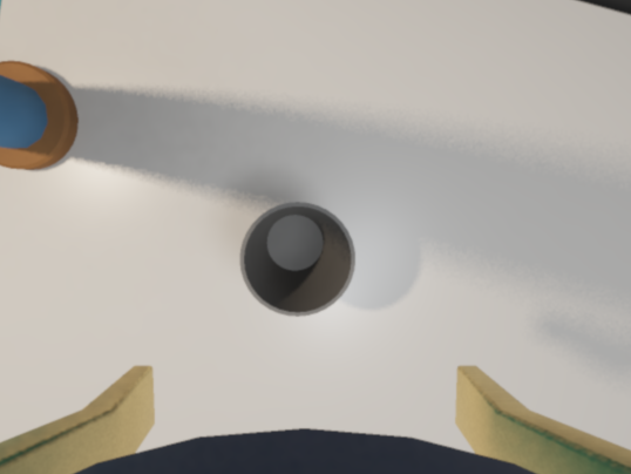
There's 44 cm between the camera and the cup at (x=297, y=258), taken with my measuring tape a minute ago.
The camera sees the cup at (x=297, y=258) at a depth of 44 cm.
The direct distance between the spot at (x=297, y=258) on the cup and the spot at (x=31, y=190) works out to 25 cm.
